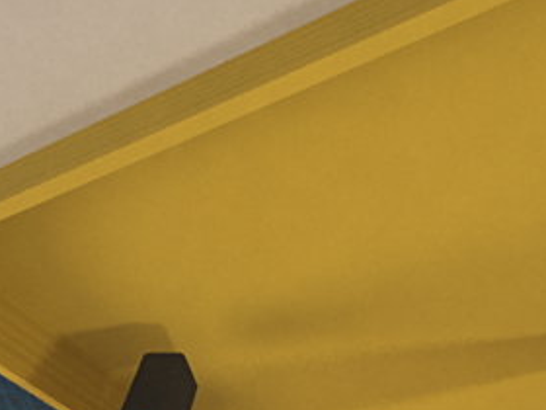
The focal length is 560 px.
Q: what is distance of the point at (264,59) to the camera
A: ~3.3 in
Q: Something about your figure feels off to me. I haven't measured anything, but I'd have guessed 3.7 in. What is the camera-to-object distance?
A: ~3.3 in
